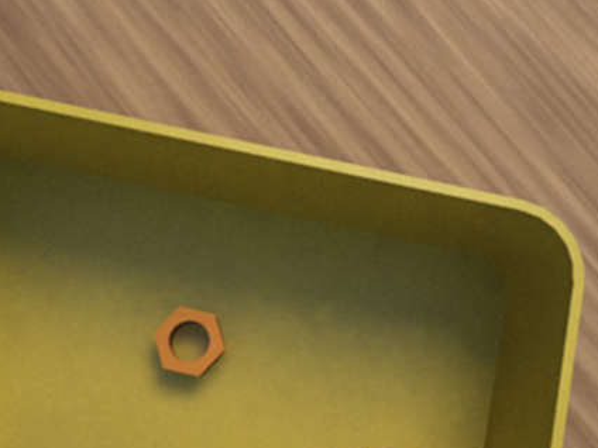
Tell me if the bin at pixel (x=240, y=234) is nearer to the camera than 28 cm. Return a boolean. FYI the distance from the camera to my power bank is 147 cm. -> true
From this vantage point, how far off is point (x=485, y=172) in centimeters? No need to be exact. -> about 24 cm
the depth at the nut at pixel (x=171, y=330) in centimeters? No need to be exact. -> about 22 cm
